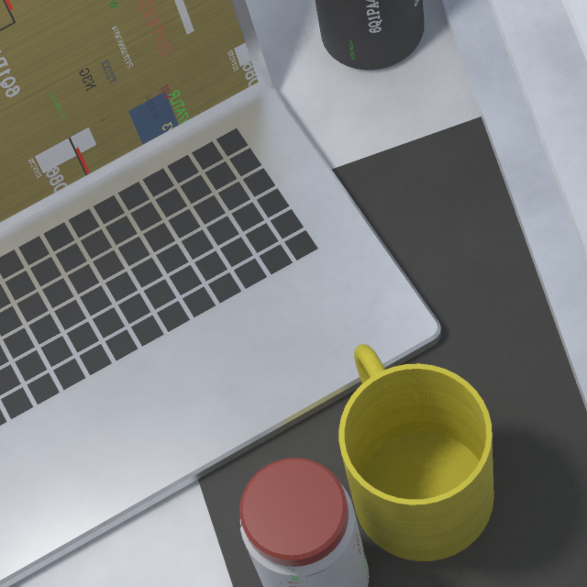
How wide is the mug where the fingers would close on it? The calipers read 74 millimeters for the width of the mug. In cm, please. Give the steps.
Real size = 7.4 cm (given)
No estimate is needed, so the answer is 7.4 cm.
